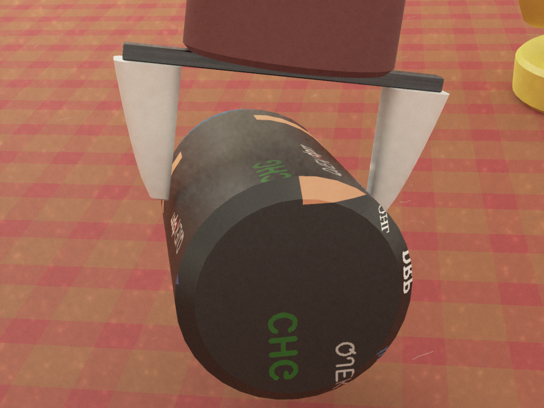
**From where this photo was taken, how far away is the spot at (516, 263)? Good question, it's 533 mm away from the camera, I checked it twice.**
533 mm

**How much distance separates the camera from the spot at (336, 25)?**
roughly 314 mm

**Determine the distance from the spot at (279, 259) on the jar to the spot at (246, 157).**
roughly 53 mm

